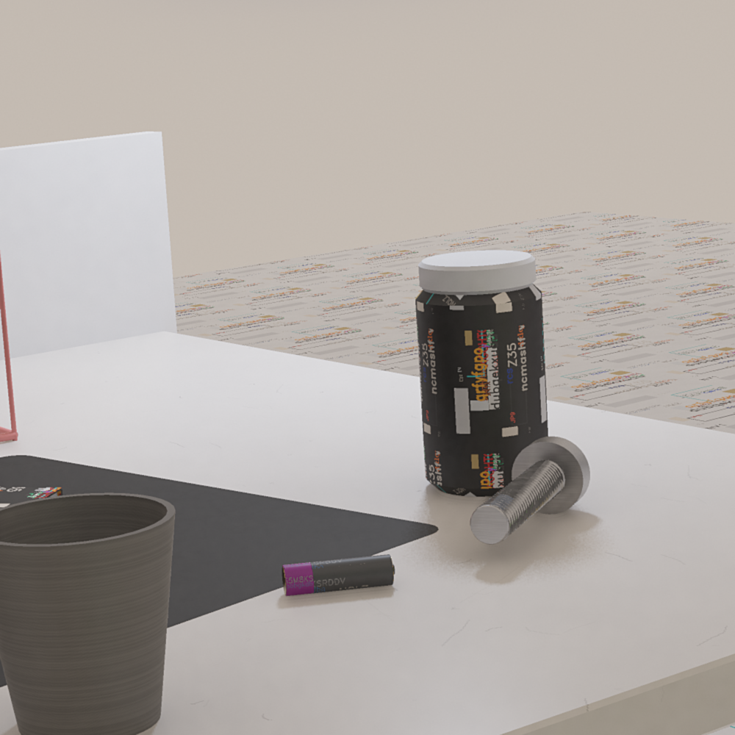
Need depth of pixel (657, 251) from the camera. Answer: 633.9 cm.
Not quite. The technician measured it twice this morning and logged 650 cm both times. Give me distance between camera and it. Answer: 650 cm.
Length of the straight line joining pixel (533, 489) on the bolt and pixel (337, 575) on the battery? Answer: 12.8 cm.
